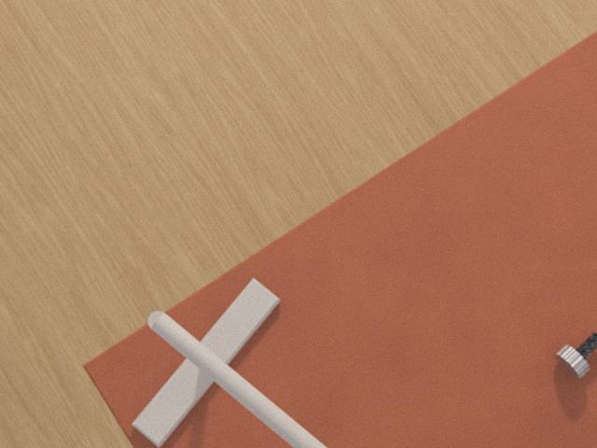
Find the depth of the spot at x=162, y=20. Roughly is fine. It's roughly 161 centimeters from the lens.
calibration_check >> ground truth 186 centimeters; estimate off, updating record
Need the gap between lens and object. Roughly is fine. 186 centimeters from the camera.
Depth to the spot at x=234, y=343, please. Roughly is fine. Depth: 101 centimeters.
